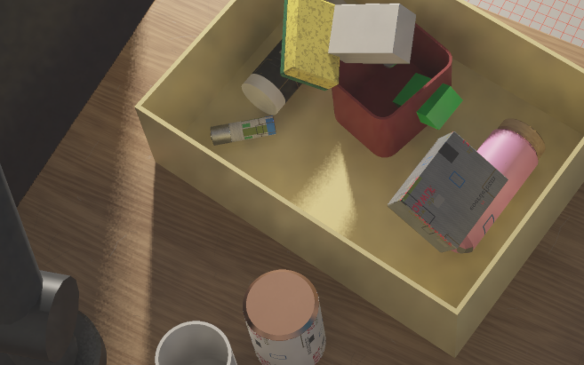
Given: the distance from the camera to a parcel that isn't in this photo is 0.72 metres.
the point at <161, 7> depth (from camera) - 1.6 metres
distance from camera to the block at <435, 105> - 1.5 metres
